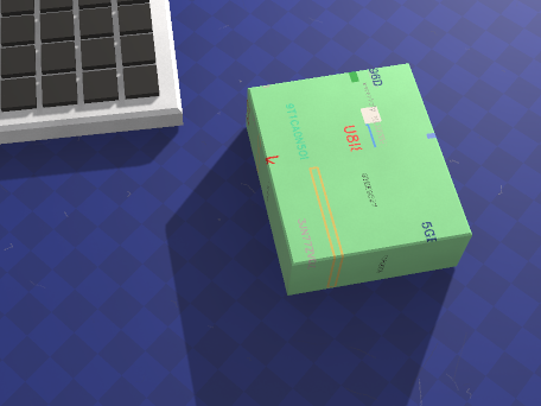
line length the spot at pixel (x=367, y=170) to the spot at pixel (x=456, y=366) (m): 0.087
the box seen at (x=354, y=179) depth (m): 0.391
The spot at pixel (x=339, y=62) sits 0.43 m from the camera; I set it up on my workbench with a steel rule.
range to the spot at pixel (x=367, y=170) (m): 0.369
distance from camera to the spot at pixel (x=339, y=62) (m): 0.43
